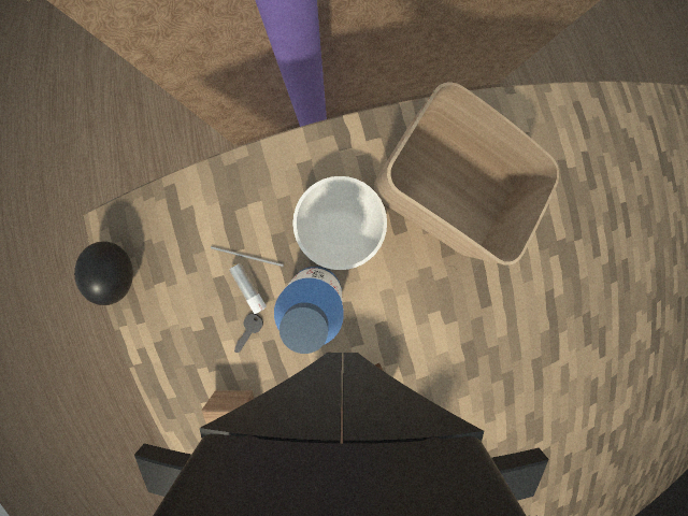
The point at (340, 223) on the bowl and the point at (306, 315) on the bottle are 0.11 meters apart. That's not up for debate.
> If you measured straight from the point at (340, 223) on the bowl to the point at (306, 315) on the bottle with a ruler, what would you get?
0.11 meters
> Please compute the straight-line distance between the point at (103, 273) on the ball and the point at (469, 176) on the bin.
0.306 meters
